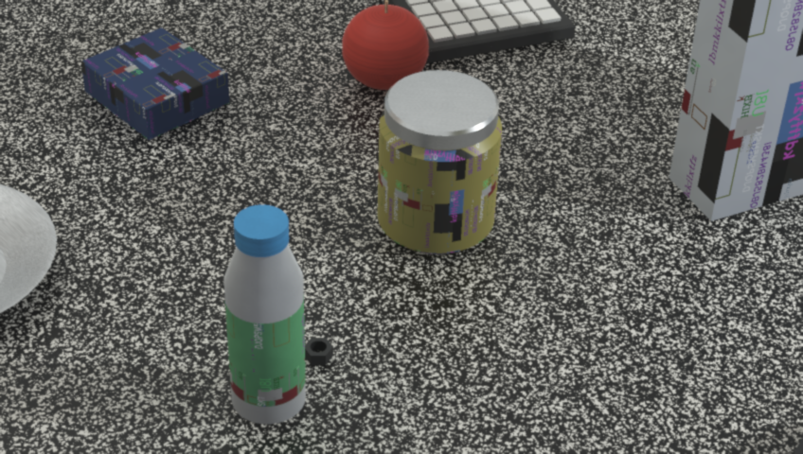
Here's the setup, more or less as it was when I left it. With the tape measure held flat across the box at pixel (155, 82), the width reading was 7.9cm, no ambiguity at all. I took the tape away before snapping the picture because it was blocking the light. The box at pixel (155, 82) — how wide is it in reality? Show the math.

Physical size = 7.9 cm (your figure)
Answer: 7.9 cm
